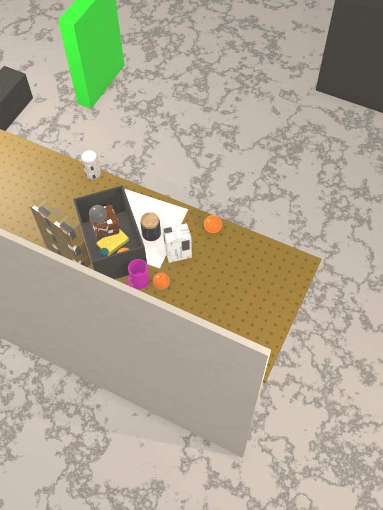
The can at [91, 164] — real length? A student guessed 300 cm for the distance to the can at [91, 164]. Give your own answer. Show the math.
Depth ~ 266.6 cm
Edges: (87, 150), (94, 178)
Size in the image = sqrt((94 - 87)**2 + (178 - 150)**2) = 29 px
Focal length ~ 640 px
Actual size = depth * size in the image / focal length = 266.6 * 29 / 640 = 12.1 cm
